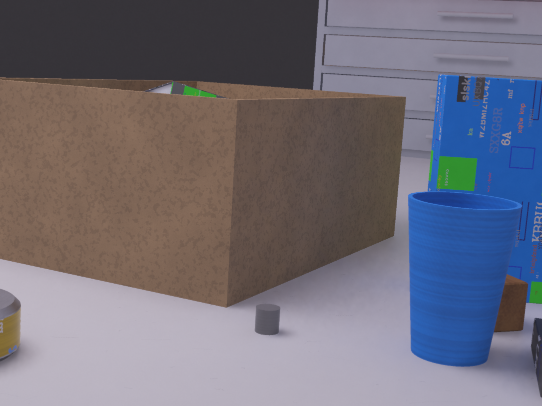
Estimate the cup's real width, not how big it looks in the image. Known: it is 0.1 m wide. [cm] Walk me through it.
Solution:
Real span ≈ 10.0 cm (your figure)
No estimate is needed, so the answer is 10.0 cm.
